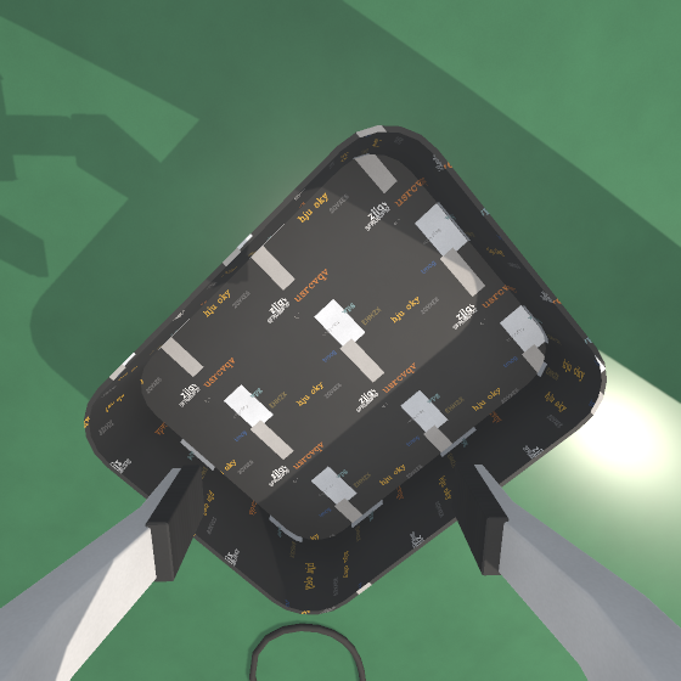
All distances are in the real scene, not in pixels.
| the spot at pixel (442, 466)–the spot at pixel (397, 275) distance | 5.1 in |
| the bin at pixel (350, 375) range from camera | 10.9 in |
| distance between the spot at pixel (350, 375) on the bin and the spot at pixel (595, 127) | 8.1 in |
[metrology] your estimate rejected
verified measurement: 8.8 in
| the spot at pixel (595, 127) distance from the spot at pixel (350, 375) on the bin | 8.8 in |
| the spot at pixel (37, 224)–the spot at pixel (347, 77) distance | 8.7 in |
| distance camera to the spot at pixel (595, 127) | 10.4 in |
